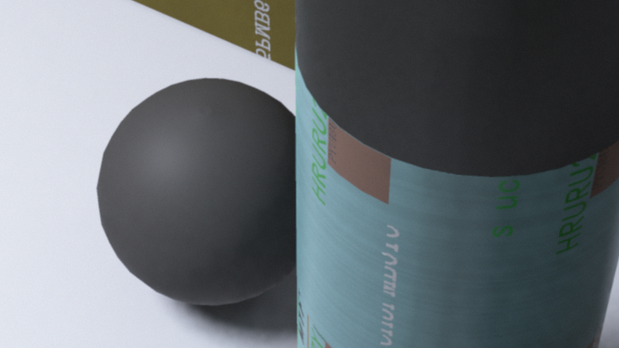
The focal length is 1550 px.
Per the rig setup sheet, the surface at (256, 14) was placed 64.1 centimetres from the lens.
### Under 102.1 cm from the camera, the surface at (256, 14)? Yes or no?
Yes.

